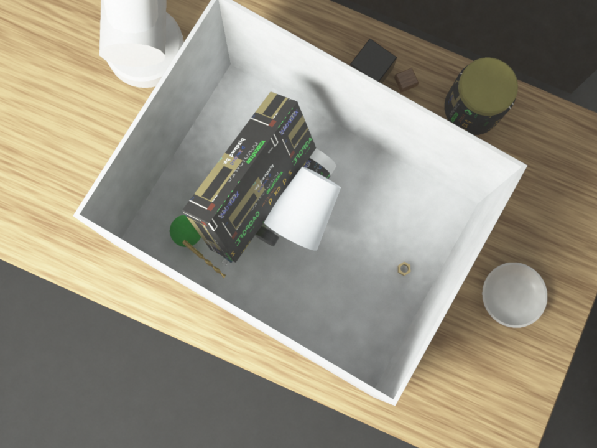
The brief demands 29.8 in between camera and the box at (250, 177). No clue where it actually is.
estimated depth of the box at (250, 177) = 37.7 in
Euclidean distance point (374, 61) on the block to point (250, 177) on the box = 11 in
